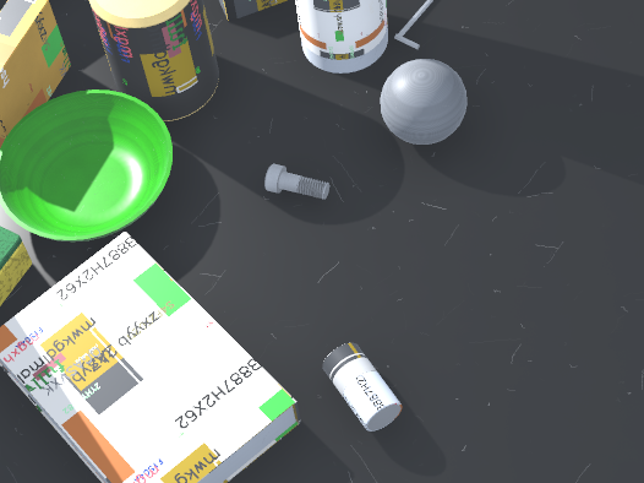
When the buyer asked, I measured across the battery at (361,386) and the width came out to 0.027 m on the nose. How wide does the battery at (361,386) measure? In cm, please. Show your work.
Physical size: about 2.7 cm (from the question)
So the width is 2.7 cm.
